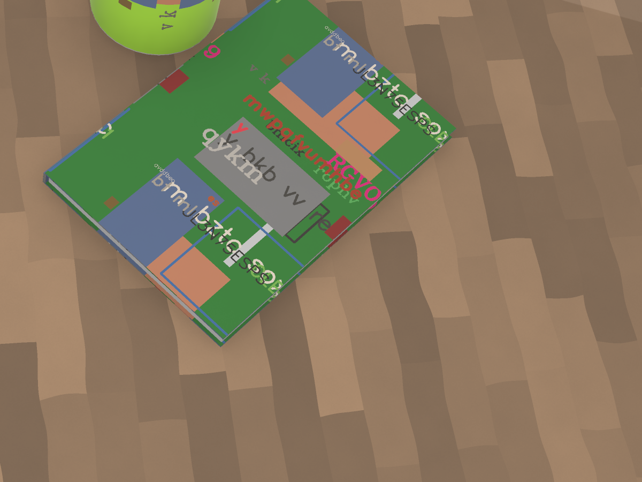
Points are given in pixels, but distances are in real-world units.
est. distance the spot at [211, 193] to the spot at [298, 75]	9.6 cm
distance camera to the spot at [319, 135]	93.9 cm
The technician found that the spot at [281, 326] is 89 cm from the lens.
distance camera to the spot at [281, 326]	89 cm
